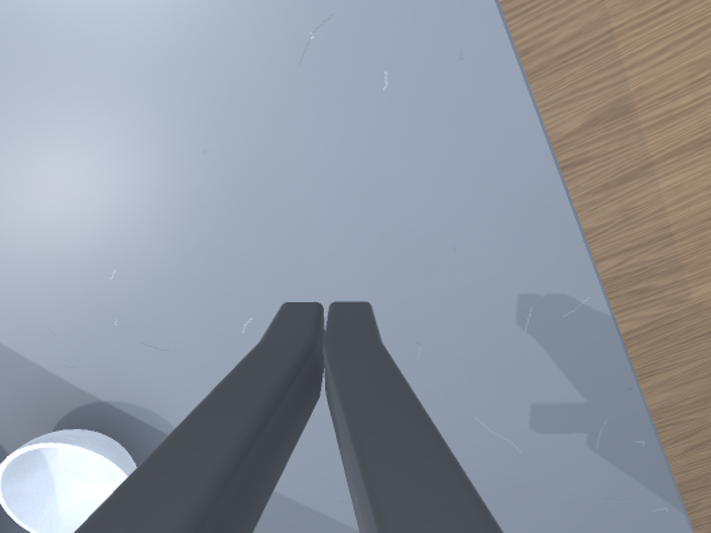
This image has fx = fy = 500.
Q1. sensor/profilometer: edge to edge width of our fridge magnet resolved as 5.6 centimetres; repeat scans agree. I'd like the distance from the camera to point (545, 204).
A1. 24.3 centimetres

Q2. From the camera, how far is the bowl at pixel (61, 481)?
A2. 31.2 centimetres

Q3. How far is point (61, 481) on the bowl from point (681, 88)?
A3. 95.4 centimetres

